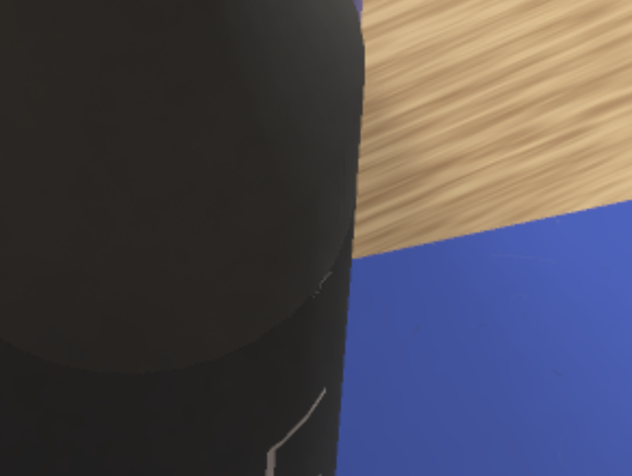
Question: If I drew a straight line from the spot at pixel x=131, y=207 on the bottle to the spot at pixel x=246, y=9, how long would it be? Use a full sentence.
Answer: Measured point to point, the spot at pixel x=131, y=207 on the bottle and the spot at pixel x=246, y=9 are 4 cm apart.

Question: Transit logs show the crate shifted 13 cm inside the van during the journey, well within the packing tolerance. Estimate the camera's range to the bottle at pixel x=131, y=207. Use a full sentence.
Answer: The bottle at pixel x=131, y=207 is at a depth of 59 cm.

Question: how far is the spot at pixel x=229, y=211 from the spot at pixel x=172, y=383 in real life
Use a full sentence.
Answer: The distance from the spot at pixel x=172, y=383 to the spot at pixel x=229, y=211 is 5 cm.

